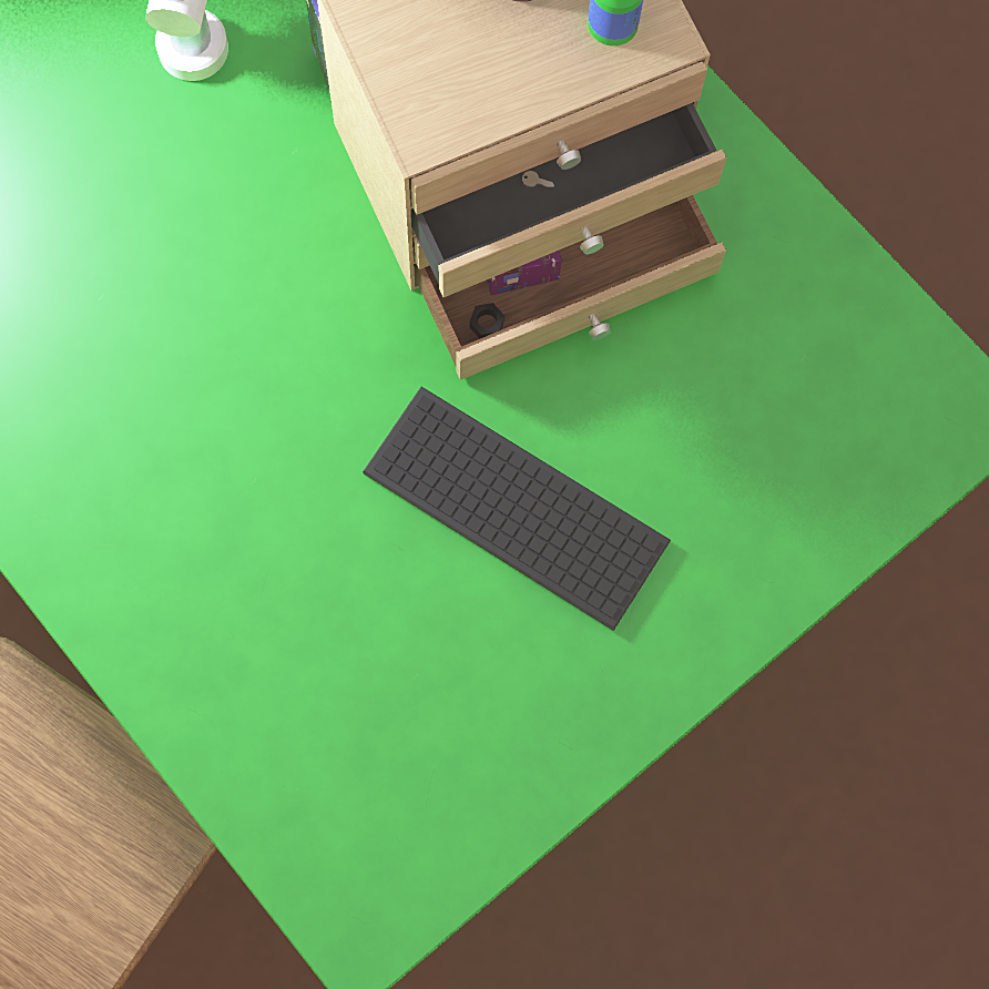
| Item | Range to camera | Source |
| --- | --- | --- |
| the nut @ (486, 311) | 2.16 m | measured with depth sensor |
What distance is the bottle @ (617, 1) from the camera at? About 1.86 m.
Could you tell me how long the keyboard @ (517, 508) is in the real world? About 0.31 m.
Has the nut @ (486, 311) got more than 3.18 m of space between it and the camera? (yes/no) No.
